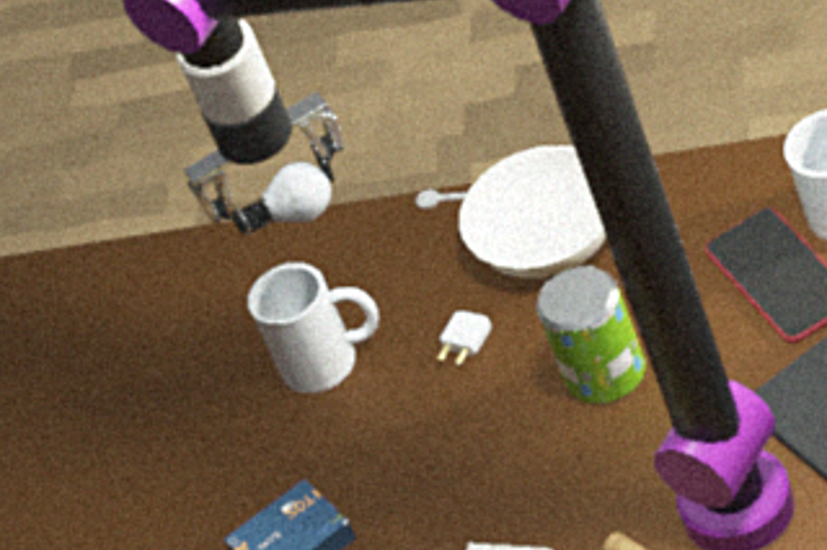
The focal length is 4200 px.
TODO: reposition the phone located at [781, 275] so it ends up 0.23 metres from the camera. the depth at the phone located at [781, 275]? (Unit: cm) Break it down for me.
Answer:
Actual size ≈ 7.8 cm
Edges: (750, 302), (811, 247)
Size in pixels = √((811 - 750)² + (302 - 247)²) = 82 px
Depth = focal length · actual size / size in pixels = 4200 · 7.8 / 82 = 399.5 cm
